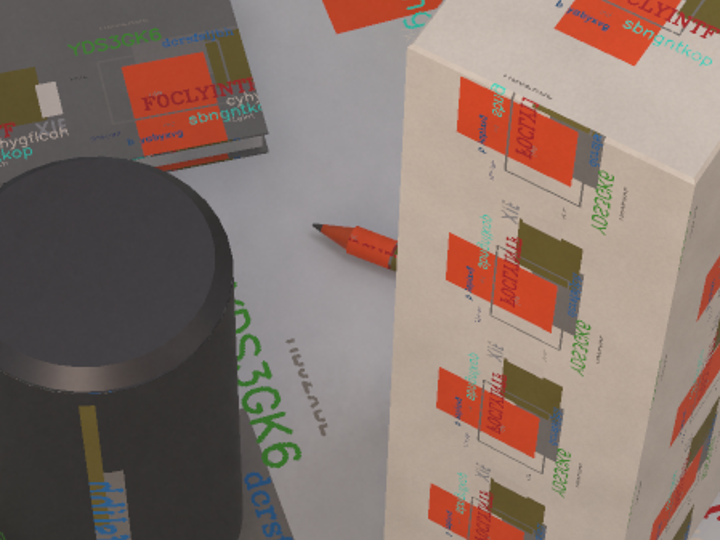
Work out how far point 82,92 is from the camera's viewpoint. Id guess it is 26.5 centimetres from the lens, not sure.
I'd estimate 80.6 centimetres.

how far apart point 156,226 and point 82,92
That's roughly 17.2 centimetres.

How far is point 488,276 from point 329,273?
Around 19.6 centimetres.

